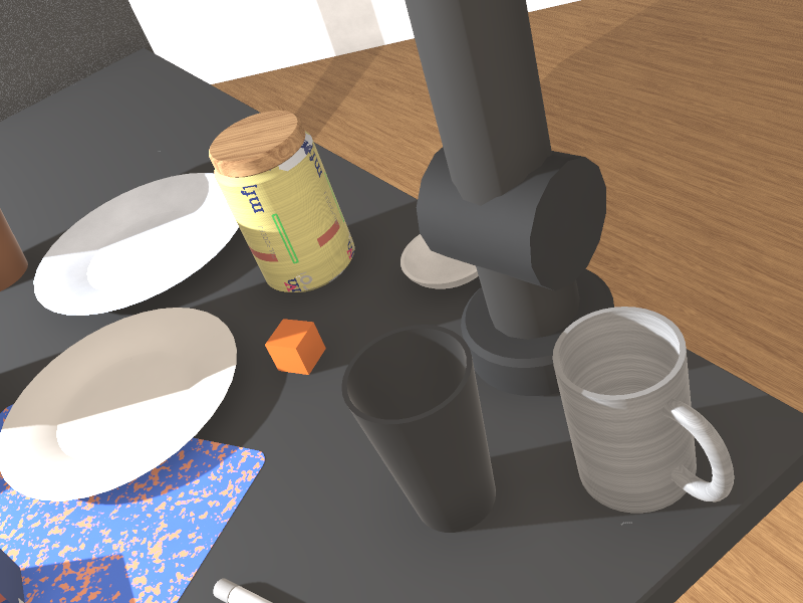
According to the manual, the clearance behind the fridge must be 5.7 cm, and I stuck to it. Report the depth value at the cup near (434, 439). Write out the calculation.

Actual span: about 6.1 cm
Edges: (383, 459), (478, 397)
Apparent span = sqrt((478 - 383)^2 + (459 - 397)^2) = 113 px
Focal length: about 830 px
Depth = focal length * actual span / apparent span = 830 * 6.1 / 113 = 44.8 cm
